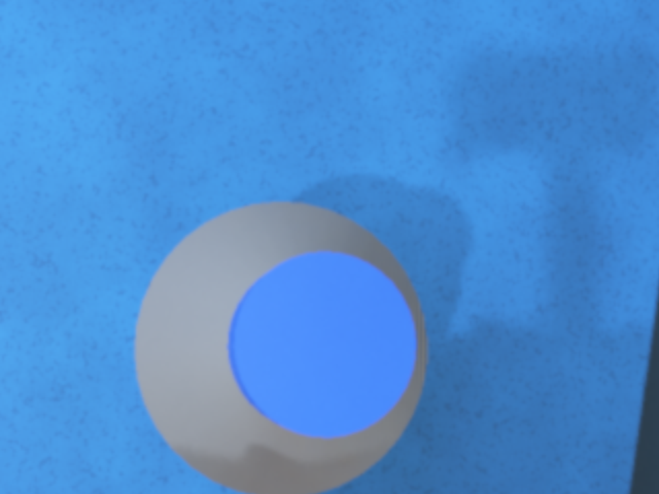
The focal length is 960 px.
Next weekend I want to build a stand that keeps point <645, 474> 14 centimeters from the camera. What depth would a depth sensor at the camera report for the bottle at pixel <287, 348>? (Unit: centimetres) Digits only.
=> 15.5
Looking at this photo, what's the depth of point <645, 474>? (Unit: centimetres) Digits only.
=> 123.4
